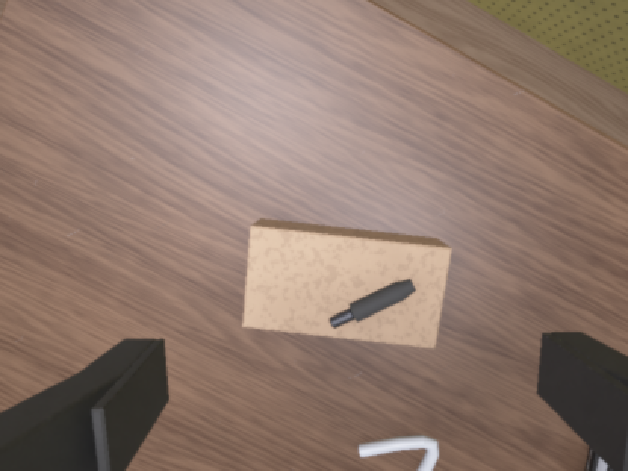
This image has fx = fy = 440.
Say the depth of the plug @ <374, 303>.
18.7 centimetres
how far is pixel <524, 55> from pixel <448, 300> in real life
90.1 centimetres
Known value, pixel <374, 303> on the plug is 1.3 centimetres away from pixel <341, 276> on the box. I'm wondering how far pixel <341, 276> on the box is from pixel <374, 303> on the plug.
1.3 centimetres
